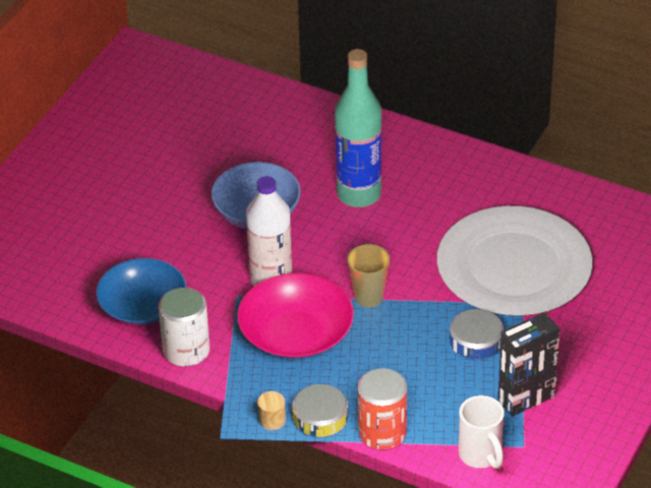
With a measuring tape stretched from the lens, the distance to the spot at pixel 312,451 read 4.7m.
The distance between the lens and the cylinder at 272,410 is 3.64m.
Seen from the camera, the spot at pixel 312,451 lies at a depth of 4.7m.
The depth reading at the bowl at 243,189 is 4.04m.
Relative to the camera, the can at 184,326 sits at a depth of 3.7m.
